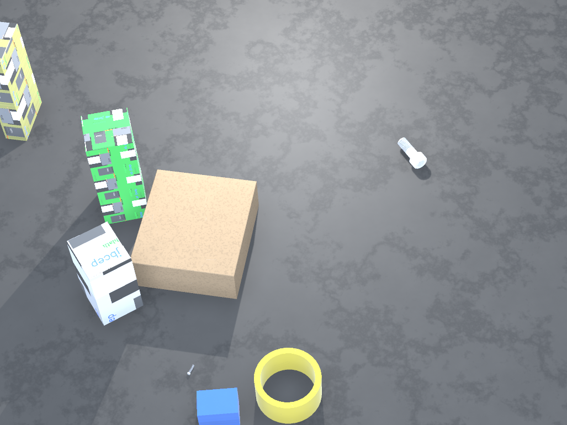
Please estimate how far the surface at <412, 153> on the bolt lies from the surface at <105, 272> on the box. 0.54 m
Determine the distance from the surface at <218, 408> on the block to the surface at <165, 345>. 0.15 m
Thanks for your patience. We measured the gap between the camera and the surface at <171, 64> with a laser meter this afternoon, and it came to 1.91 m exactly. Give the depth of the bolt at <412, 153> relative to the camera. 1.76 m
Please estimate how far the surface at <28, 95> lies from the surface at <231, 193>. 0.38 m
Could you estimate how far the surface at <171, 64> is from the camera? 1.91 m
